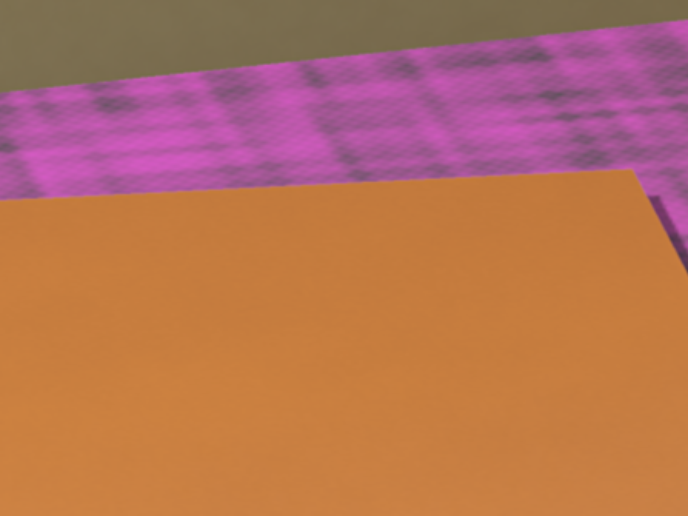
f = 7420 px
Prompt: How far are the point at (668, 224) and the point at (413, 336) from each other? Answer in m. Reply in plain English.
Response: Roughly 0.045 m.

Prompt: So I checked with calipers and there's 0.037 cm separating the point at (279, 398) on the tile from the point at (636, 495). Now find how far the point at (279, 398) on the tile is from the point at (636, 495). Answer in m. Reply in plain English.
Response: That 0.037 cm doesn't fit this picture. I'd estimate 0.037 m.

